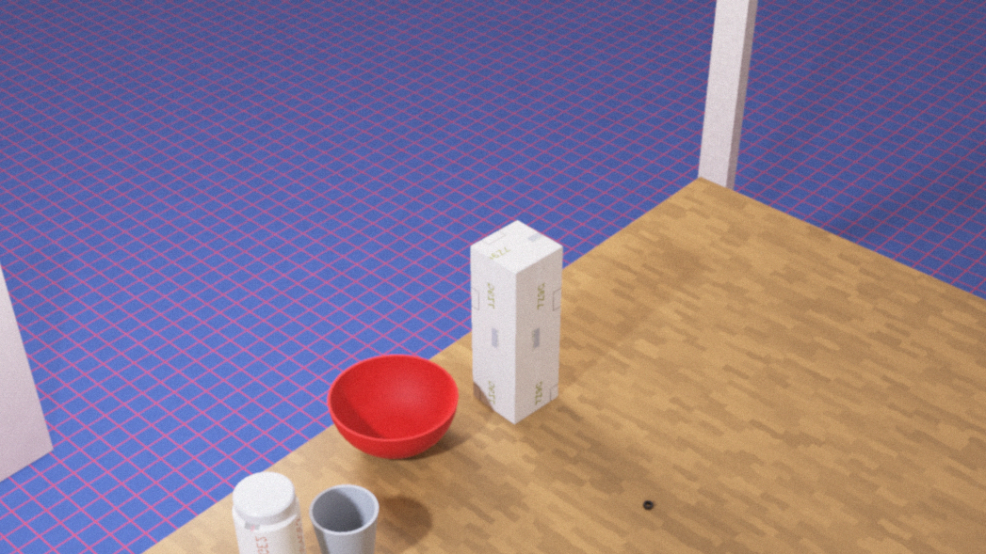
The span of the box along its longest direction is 0.23 m.
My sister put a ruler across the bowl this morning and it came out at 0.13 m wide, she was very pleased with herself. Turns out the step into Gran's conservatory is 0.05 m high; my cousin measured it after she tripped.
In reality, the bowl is 0.13 m wide.
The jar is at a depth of 1.17 m.
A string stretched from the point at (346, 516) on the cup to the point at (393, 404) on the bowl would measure 0.2 m.
